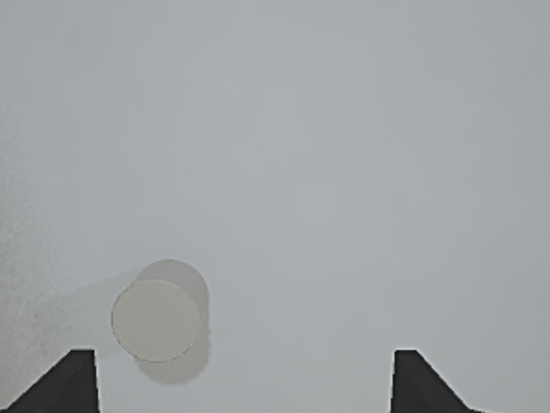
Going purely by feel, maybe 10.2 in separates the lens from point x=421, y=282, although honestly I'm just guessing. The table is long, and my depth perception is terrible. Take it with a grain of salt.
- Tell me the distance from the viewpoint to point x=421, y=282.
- 8 in
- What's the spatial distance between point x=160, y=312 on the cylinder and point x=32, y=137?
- 3.4 in
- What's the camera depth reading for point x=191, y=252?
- 7.8 in
